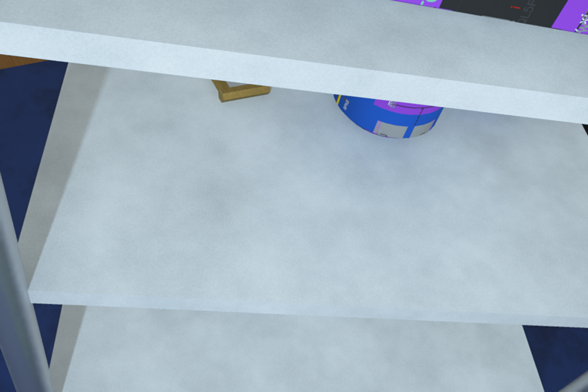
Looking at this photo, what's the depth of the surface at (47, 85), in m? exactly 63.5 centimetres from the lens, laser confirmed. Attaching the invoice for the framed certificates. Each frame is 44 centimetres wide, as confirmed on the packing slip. 0.635 m
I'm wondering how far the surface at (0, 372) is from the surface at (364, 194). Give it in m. 0.319 m
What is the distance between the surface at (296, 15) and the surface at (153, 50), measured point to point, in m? 0.041 m
